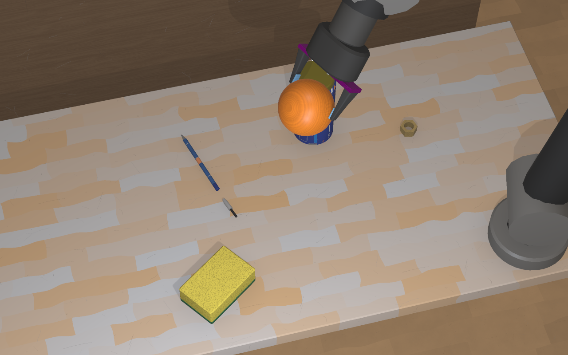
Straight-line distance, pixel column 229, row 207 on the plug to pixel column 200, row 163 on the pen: 0.1 meters.
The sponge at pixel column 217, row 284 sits 1.93 meters from the camera.
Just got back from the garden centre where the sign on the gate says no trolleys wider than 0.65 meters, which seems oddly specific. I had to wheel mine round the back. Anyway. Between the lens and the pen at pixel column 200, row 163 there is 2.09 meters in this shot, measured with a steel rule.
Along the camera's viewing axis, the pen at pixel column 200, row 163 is 2.09 meters out.
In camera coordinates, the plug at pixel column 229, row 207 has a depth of 2.04 meters.
